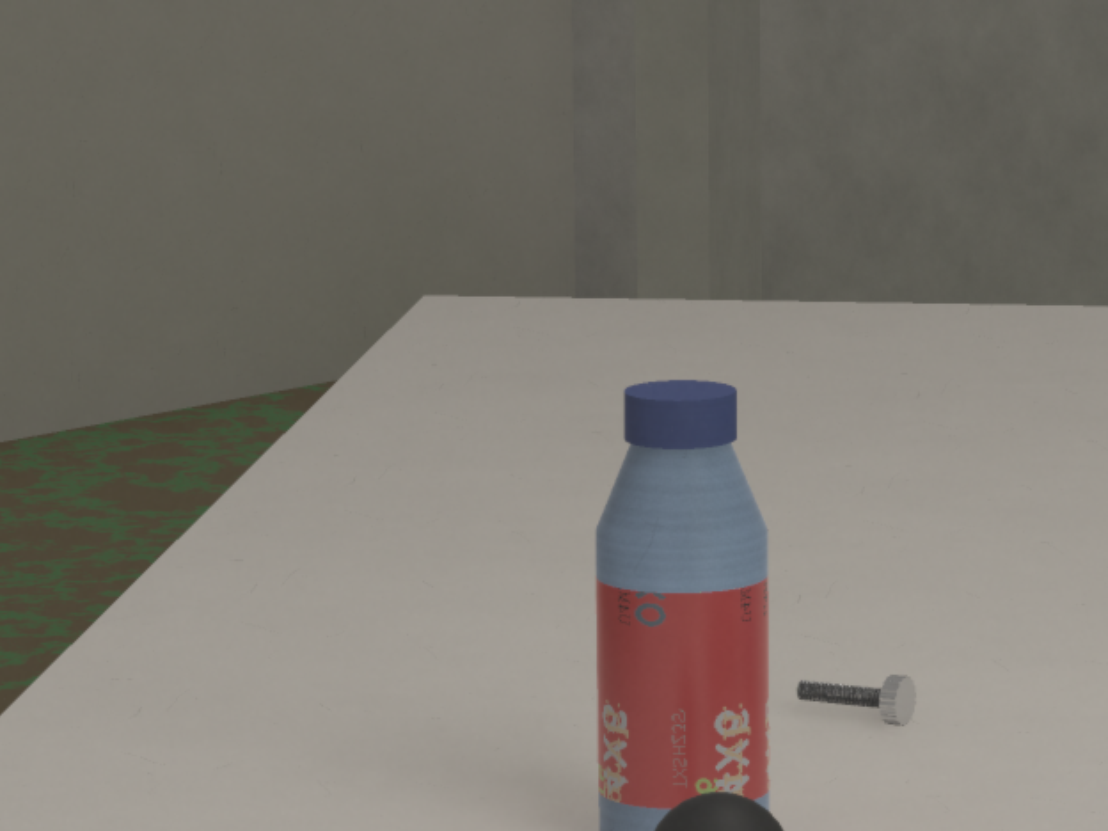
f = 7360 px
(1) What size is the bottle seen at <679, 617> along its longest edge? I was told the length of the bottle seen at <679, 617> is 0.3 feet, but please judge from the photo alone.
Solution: Around 0.4 feet.
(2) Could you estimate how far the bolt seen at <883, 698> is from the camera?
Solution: Around 6.9 feet.
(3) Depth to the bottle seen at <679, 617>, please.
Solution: Around 6.4 feet.
